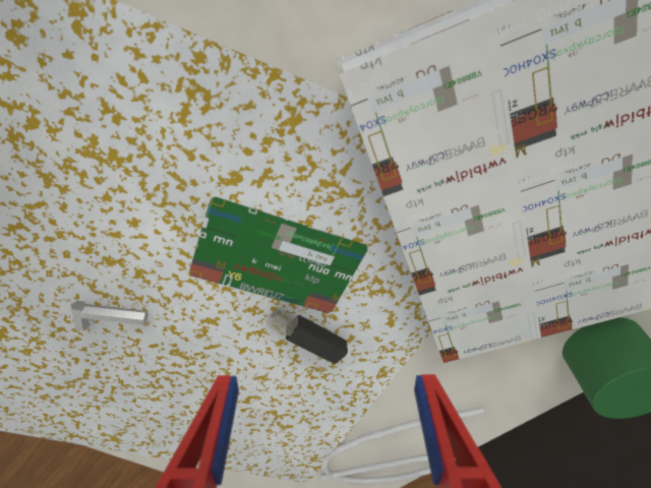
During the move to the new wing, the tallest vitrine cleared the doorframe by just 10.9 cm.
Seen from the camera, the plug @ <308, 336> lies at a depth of 25.3 cm.
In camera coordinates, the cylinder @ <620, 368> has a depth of 24.6 cm.
